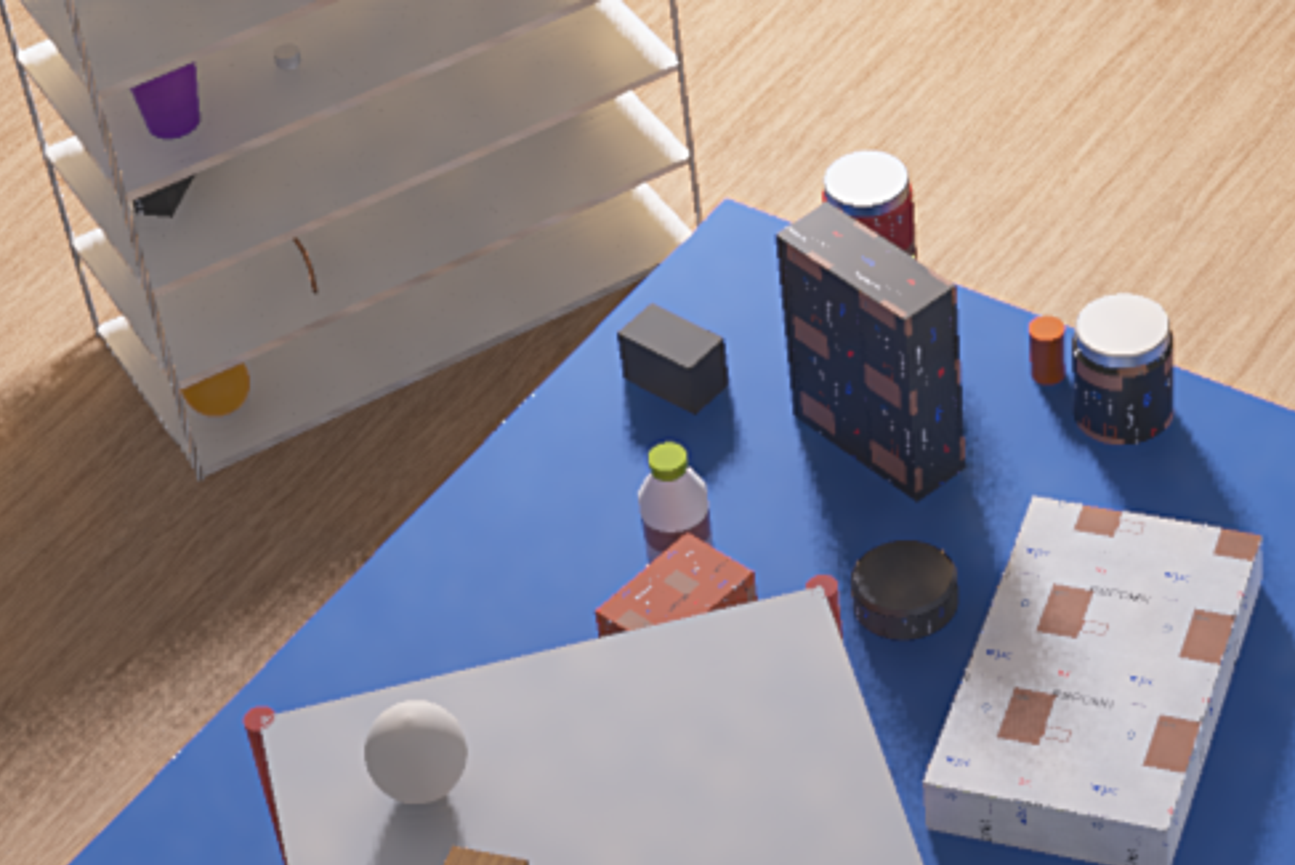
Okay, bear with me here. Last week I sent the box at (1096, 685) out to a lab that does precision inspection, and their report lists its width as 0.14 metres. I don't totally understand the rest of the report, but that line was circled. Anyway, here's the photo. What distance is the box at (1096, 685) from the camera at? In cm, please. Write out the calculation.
Physical size = 14.0 cm (from the question)
Edges: (976, 644), (1216, 720)
Size in pixels = sqrt((1216 - 976)^2 + (720 - 644)^2) = 252 px
Focal length ≈ 3460 px
Distance from the camera = focal length * physical size / size in pixels = 3460 * 14.0 / 252 = 192.2 cm
